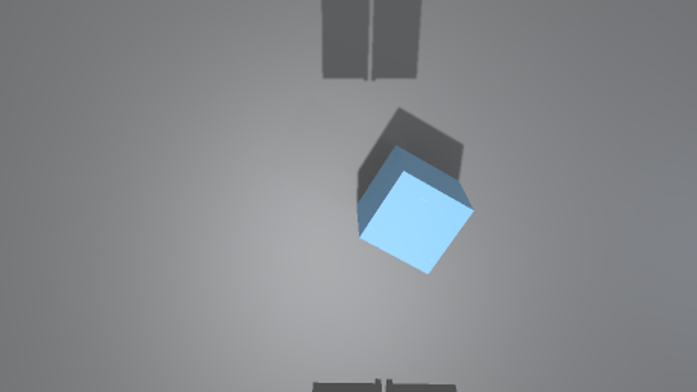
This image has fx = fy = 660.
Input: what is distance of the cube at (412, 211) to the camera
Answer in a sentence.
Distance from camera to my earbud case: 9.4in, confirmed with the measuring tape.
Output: The cube at (412, 211) sits about 8in away.
